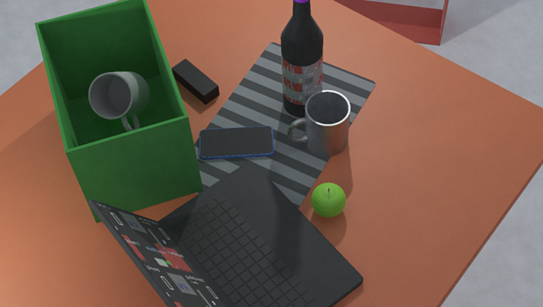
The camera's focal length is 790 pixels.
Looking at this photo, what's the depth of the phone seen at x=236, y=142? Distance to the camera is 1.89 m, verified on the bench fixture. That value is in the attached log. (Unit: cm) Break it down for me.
Depth = 189.0 cm (your figure)
Answer: 189.0 cm
